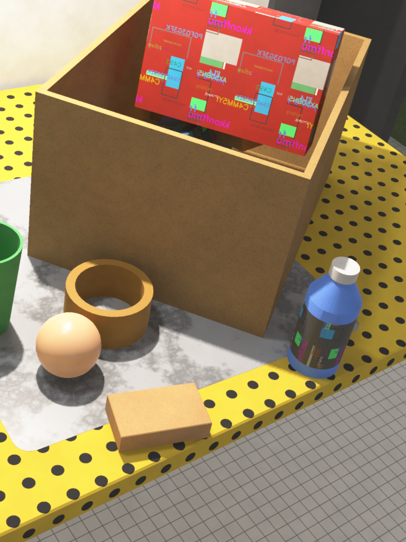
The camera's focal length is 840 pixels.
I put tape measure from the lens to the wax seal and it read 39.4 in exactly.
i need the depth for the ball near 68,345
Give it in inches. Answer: 32.5
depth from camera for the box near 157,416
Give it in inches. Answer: 32.3
